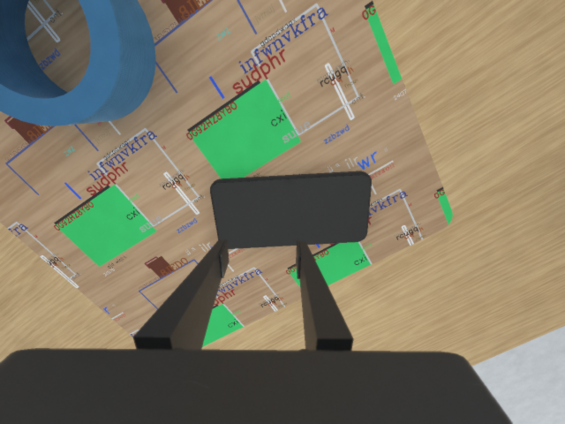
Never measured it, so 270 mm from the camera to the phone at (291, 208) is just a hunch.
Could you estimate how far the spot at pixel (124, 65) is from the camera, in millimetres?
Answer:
roughly 158 mm
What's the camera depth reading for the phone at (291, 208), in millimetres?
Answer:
roughly 233 mm
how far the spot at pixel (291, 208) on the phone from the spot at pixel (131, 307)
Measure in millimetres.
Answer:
roughly 214 mm
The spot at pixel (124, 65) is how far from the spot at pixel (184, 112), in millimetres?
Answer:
roughly 54 mm
